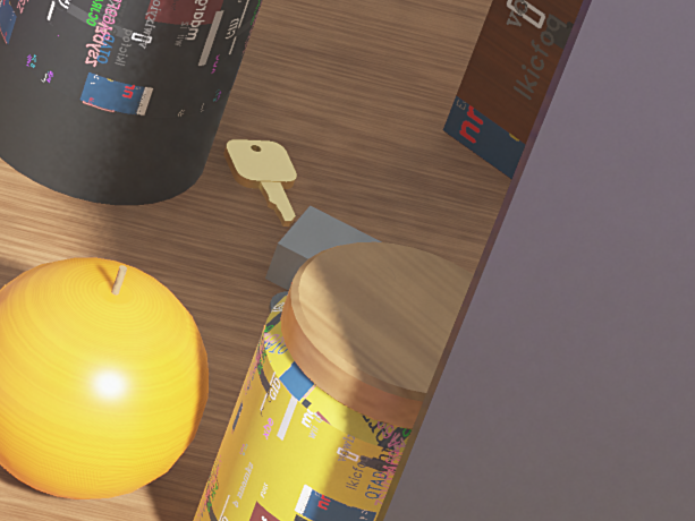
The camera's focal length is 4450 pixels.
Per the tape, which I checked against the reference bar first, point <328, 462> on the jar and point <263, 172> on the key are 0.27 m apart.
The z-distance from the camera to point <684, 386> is 1.3 m.
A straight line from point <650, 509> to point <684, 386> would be 0.05 m long.
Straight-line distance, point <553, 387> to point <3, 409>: 0.2 m.
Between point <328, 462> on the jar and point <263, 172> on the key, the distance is 0.27 m.
